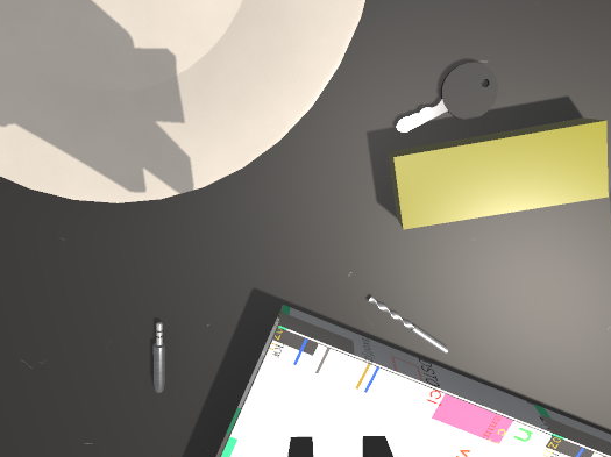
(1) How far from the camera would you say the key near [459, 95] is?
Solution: 24.6cm
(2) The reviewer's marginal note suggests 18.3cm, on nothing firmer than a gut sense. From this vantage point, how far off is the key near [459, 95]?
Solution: 24.6cm
